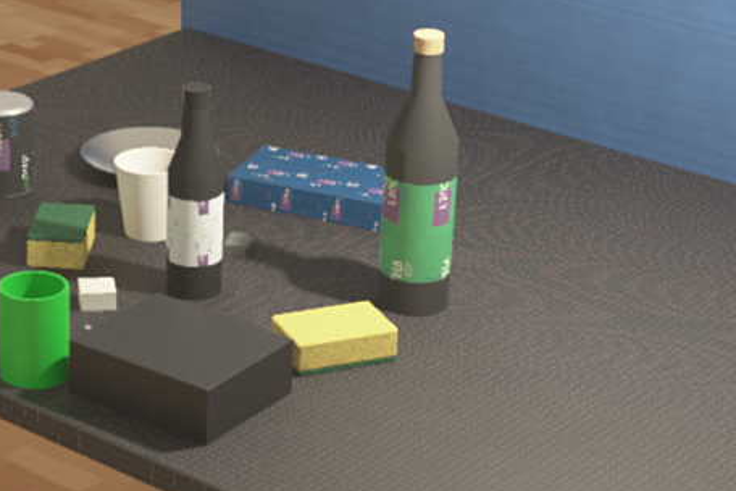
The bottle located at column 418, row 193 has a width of 0.08 metres.
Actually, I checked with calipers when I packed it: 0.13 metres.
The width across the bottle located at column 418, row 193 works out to 0.13 metres.
